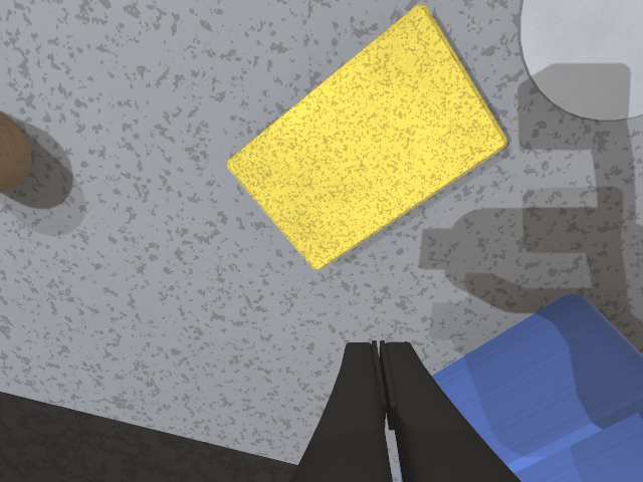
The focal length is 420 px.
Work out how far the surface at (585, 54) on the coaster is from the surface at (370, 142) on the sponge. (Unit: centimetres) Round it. 10 cm
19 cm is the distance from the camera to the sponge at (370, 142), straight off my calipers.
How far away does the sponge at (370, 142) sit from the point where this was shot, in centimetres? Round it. 19 cm
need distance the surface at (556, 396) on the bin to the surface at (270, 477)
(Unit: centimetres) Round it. 163 cm
